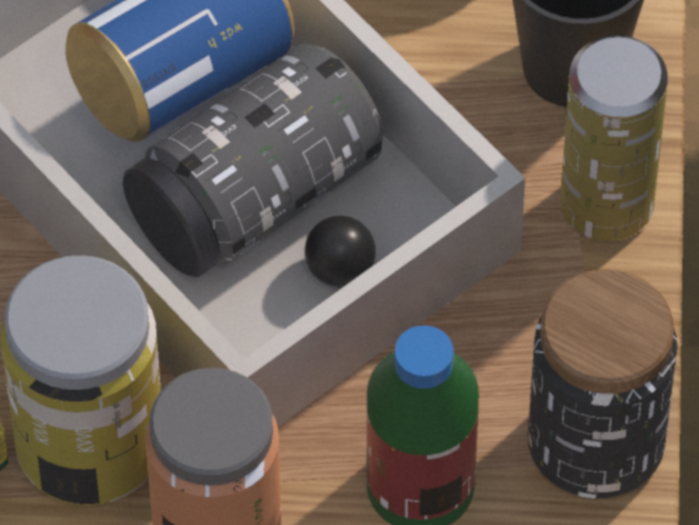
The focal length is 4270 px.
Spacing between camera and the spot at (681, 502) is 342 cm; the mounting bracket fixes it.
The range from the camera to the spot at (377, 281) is 239 cm.
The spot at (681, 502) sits 342 cm from the camera.
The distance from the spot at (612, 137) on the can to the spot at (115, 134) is 29 cm.
